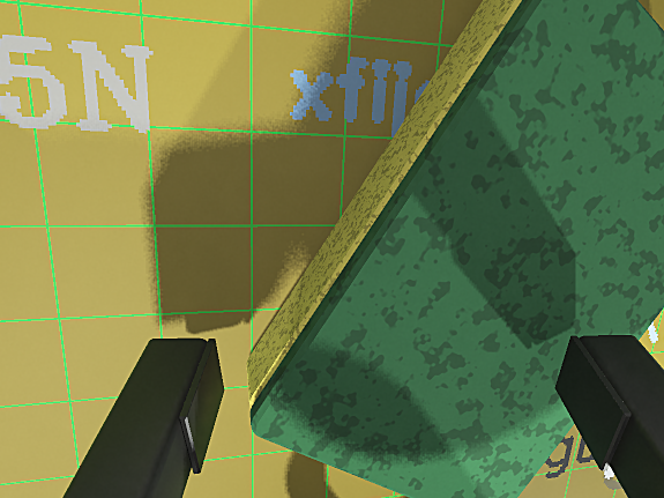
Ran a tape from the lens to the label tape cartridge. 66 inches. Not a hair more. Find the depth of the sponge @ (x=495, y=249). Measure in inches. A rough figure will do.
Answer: 3
